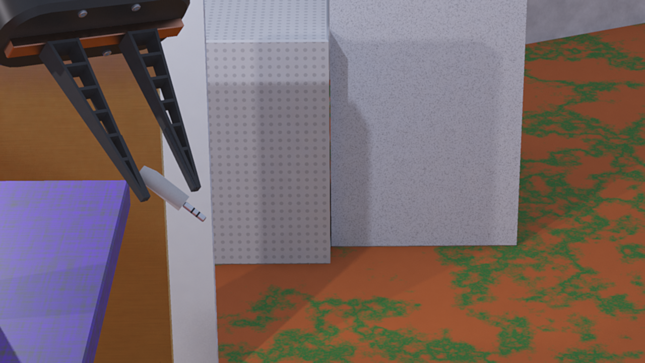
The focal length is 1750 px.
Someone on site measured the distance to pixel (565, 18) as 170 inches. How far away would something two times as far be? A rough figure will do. 340 inches
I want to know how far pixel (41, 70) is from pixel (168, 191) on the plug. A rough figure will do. roughly 36 inches
